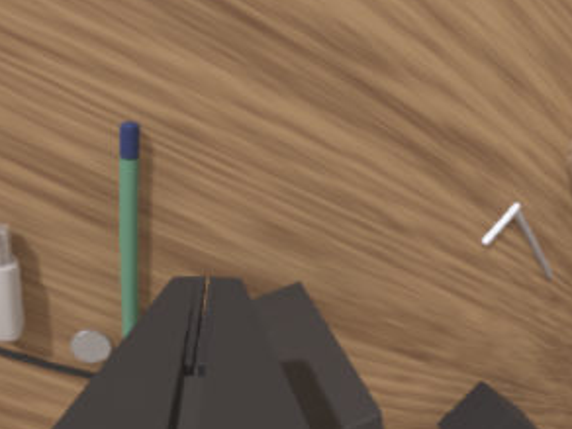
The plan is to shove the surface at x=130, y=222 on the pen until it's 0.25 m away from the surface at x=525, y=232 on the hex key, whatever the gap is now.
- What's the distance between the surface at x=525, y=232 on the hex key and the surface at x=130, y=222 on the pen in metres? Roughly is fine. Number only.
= 0.21
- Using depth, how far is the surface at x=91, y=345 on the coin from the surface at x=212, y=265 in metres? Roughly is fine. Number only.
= 0.07
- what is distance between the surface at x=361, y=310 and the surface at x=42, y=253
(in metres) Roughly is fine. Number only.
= 0.16
